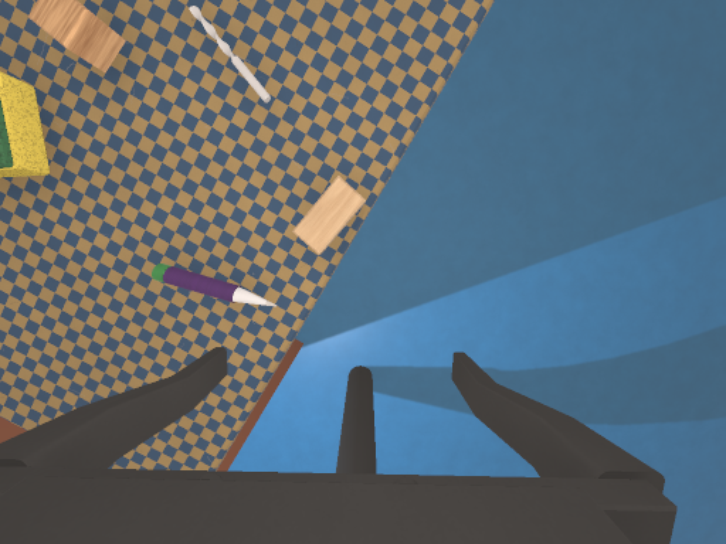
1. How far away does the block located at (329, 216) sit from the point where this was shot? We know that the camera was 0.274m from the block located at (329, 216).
No need to estimate: it's 0.274m.
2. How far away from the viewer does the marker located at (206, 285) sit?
That's 0.285m.
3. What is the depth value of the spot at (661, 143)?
1.156m from the camera.
